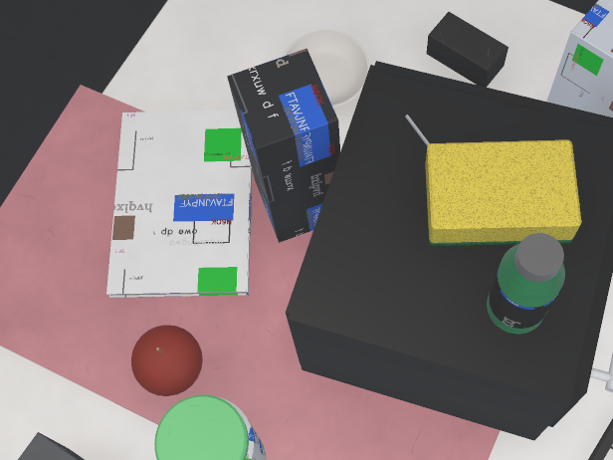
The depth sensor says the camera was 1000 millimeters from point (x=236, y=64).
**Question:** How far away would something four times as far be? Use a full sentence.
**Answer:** That would be 4000 millimeters.

